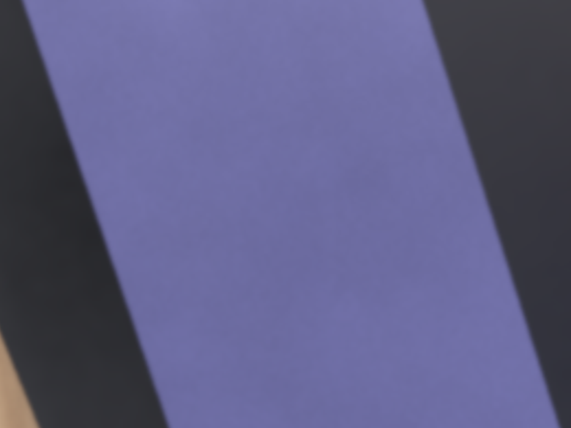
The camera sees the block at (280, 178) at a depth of 6.8 inches.
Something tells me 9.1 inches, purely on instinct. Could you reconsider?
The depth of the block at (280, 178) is 6.8 inches.
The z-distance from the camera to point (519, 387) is 7.1 inches.
